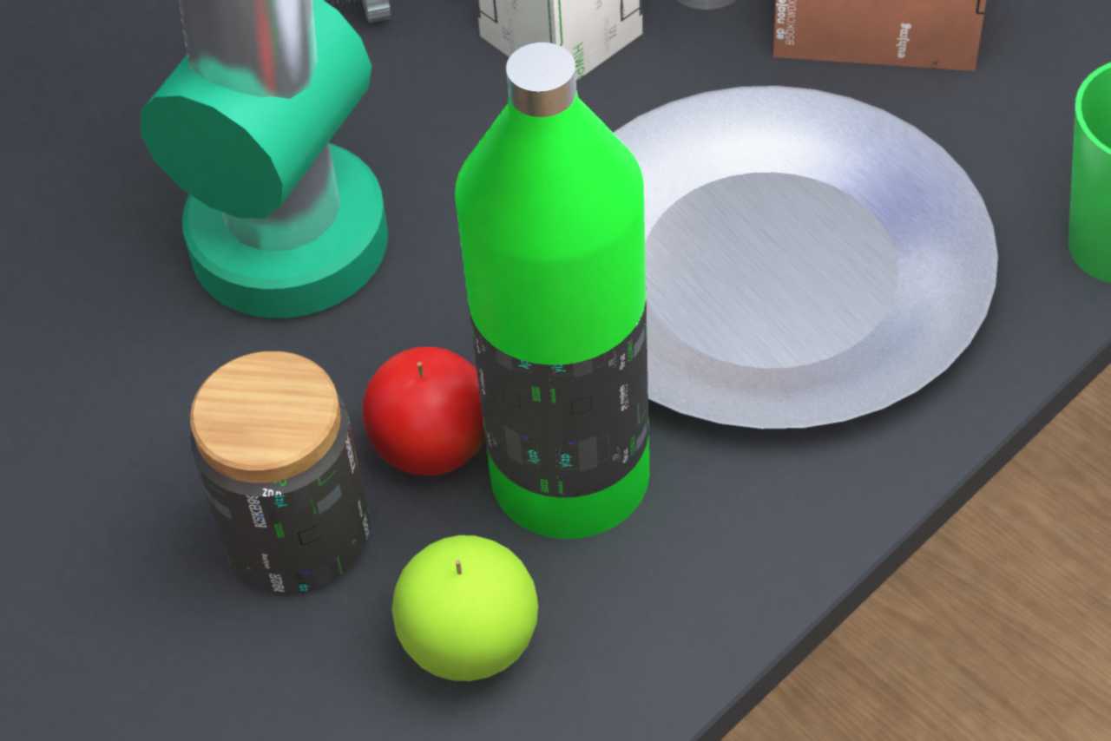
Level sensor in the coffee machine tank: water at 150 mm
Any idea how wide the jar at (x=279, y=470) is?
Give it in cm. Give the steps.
Distance from the camera ≈ 106.1 cm
Edges: (206, 493), (354, 449)
Span in pixels = √((354 - 206)² + (493 - 449)²) = 154 px
Focal length ≈ 2100 px
True span = distance from the camera × span in pixels / focal length = 106.1 × 154 / 2100 = 7.8 cm
